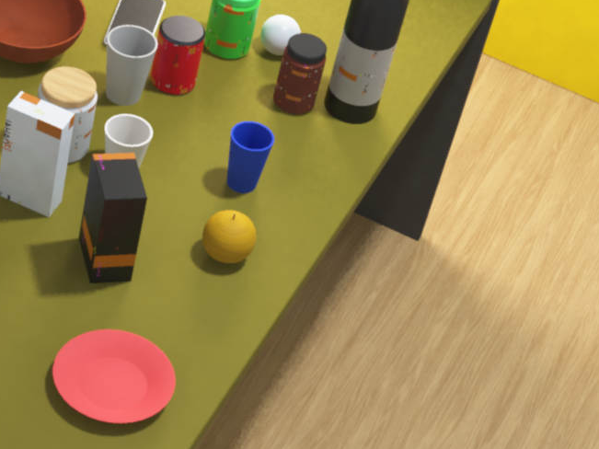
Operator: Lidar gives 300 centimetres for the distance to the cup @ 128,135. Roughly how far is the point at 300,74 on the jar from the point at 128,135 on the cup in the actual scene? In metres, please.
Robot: 0.3
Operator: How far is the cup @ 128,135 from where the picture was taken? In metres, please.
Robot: 3
